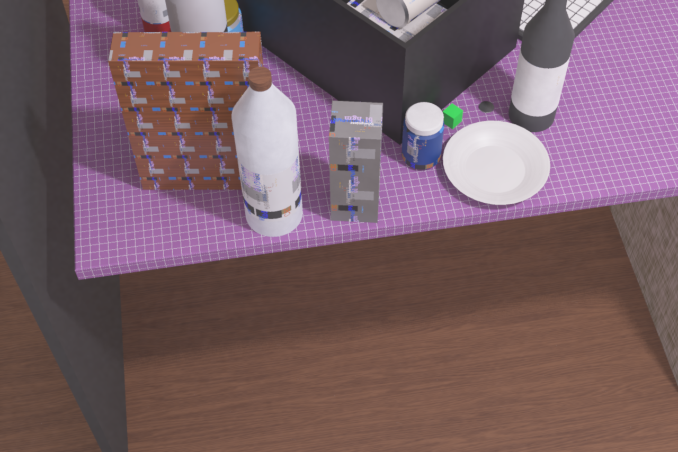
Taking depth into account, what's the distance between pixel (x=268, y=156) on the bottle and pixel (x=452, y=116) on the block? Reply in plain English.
The 3D distance between pixel (x=268, y=156) on the bottle and pixel (x=452, y=116) on the block comes to 0.39 m.
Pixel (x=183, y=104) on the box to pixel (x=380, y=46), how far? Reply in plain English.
A straight line from pixel (x=183, y=104) on the box to pixel (x=380, y=46) would be 0.31 m long.
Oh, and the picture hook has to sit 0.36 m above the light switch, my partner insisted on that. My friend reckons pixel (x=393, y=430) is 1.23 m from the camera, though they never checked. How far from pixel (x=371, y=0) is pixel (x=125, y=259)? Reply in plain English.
The vector from pixel (x=125, y=259) to pixel (x=371, y=0) has a length of 0.64 m.
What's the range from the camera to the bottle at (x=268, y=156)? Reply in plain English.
The z-distance from the camera to the bottle at (x=268, y=156) is 1.43 m.
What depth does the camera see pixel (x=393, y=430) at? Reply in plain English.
The range from the camera to pixel (x=393, y=430) is 2.31 m.
